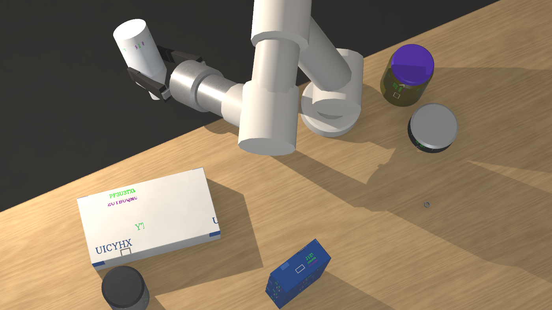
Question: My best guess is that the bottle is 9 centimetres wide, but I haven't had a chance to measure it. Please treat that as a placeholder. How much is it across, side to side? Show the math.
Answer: Distance ≈ 154.8 cm
Edge pixels: (127, 64), (157, 50)
Size in pixels = √((157 - 127)² + (64 - 50)²) = 33 px
Focal length ≈ 970 px
Real size = distance × size in pixels / focal length = 154.8 × 33 / 970 = 5.3 cm
